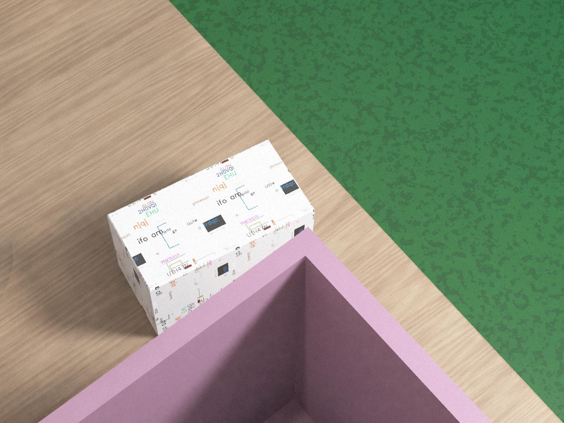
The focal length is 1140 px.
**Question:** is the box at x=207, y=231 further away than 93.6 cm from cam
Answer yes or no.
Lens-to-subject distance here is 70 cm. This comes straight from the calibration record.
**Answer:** No

